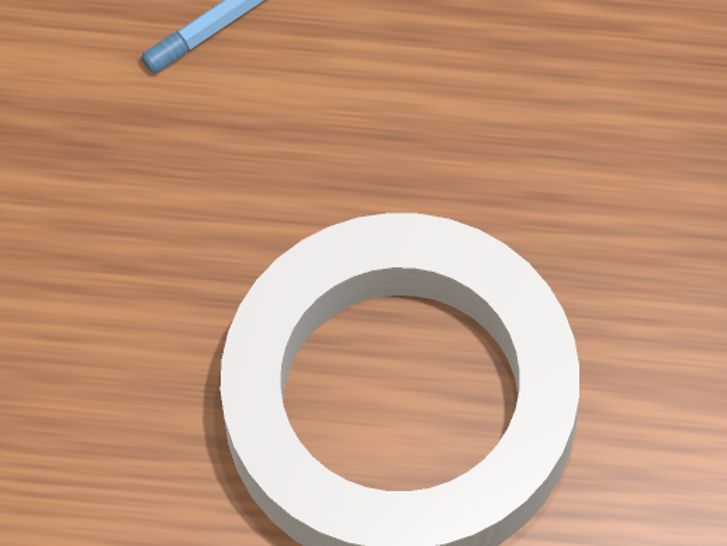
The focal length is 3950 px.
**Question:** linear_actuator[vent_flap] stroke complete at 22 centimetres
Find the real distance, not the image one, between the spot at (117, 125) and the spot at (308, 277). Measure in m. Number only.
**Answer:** 0.09

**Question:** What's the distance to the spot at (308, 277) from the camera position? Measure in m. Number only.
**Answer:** 1.27

